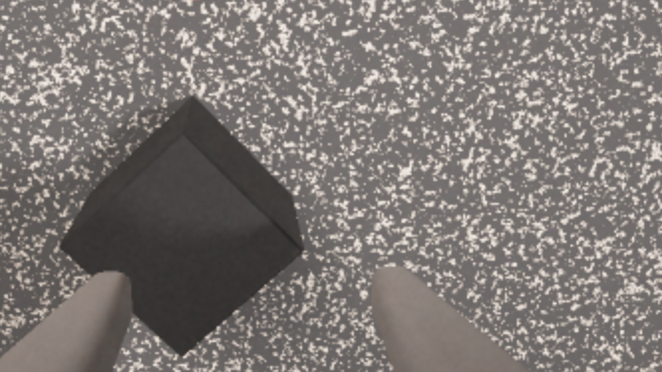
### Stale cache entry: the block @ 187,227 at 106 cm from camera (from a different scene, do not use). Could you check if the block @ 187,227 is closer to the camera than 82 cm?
yes

